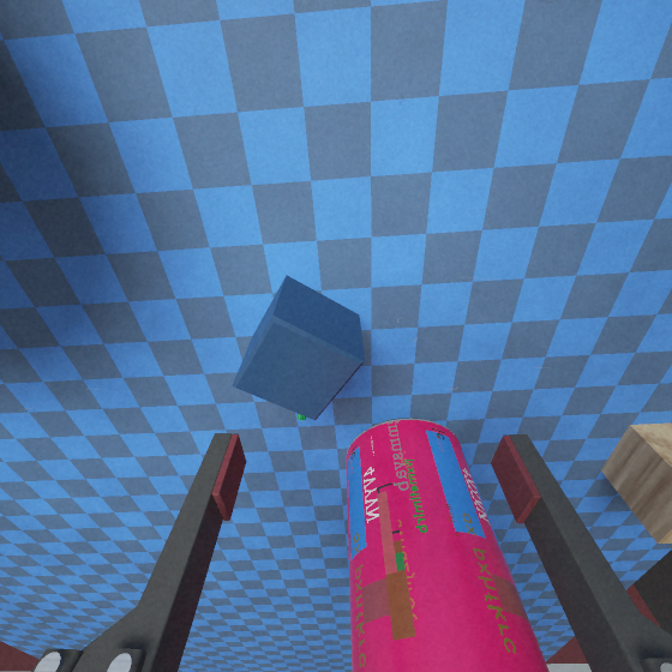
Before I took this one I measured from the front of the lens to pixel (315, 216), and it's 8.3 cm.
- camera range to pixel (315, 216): 8.3 cm
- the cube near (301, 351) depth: 7.6 cm
